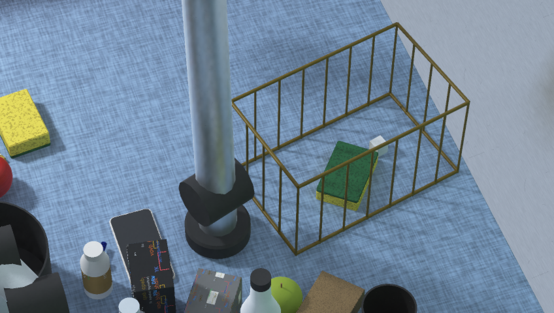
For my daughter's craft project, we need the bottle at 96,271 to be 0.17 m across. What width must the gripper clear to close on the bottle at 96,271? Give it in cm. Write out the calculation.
Depth ≈ 249.7 cm
Edge pixels: (81, 272), (109, 268)
Size in the image = √((109 - 81)² + (272 - 268)²) = 28 px
Focal length ≈ 1610 px
Actual size = depth × size in the image / focal length = 249.7 × 28 / 1610 = 4.3 cm
